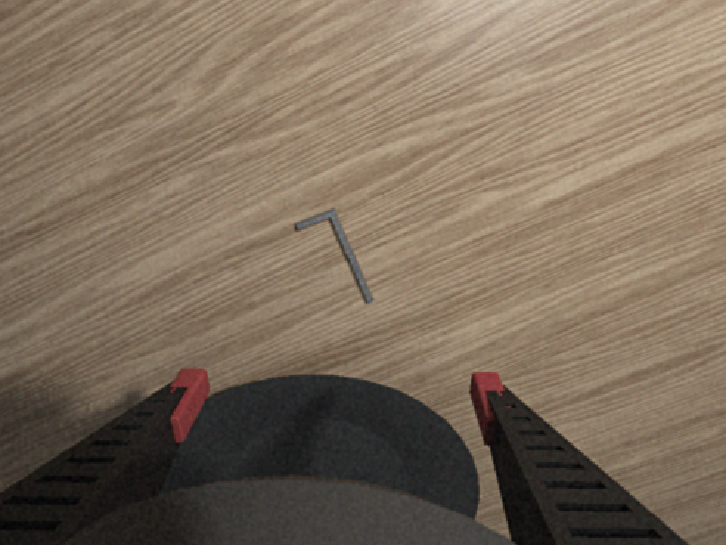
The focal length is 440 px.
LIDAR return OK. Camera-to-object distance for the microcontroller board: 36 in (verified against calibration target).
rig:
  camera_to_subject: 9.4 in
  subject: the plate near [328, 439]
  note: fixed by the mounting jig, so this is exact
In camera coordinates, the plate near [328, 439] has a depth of 9.4 in.
